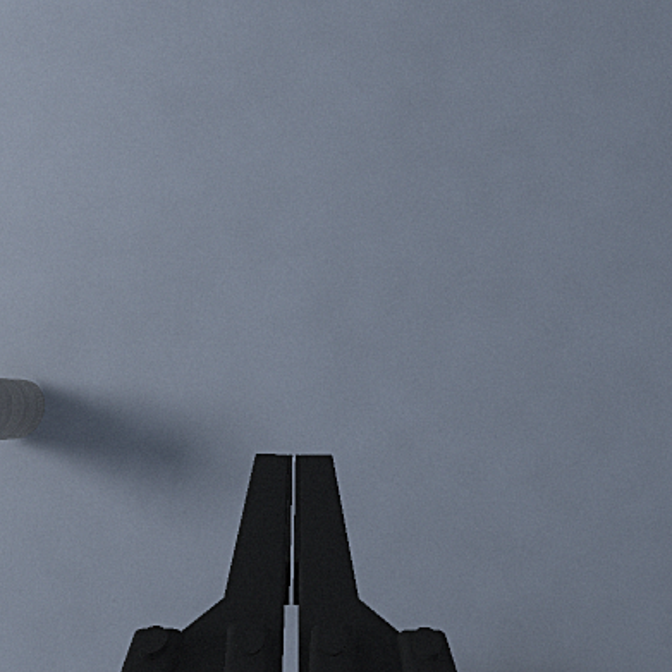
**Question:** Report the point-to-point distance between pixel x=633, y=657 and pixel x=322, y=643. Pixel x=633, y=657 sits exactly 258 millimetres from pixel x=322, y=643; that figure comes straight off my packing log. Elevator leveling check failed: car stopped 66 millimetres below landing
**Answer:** Based on your figure, 258 millimetres.

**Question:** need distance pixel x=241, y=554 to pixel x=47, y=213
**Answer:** I get 304 millimetres.

